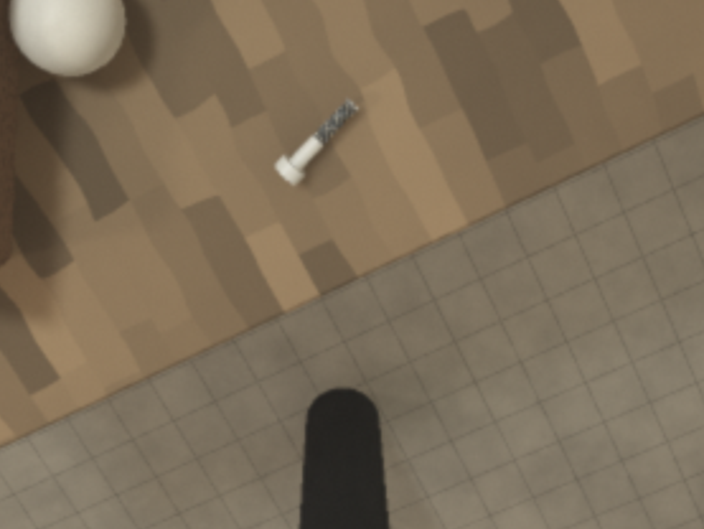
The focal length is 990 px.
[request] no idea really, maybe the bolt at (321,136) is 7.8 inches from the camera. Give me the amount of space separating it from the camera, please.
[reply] 14.6 inches or so.
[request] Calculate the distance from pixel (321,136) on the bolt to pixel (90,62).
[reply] Estimated: 3.5 inches.
